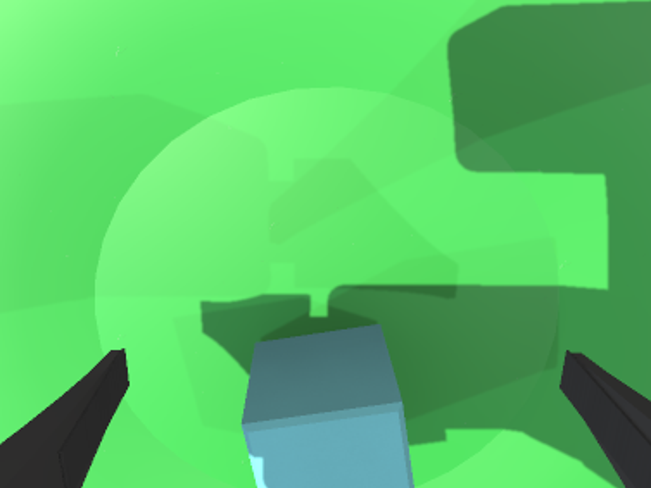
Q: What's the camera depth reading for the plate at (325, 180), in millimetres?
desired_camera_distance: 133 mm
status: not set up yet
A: 148
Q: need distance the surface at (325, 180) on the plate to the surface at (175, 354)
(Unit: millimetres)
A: 77
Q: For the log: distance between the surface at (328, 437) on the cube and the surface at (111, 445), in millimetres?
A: 90
